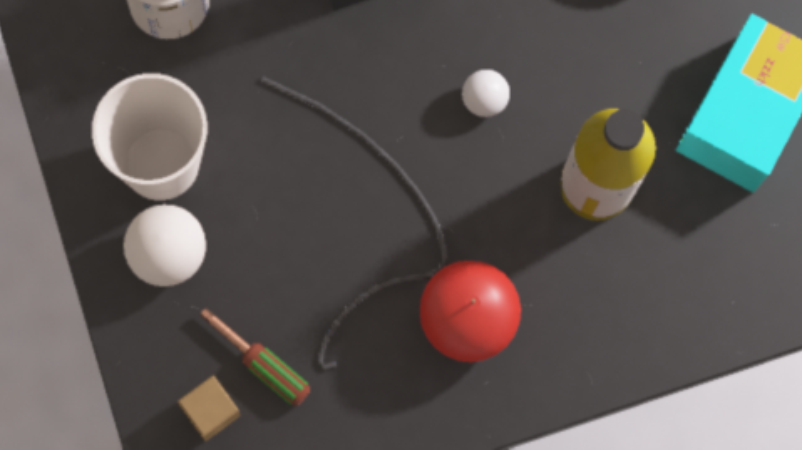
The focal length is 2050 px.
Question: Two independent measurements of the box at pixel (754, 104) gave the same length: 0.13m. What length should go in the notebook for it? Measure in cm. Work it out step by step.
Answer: Real size = 13.0 cm (from the question)
No estimate is needed, so the answer is 13.0 cm.
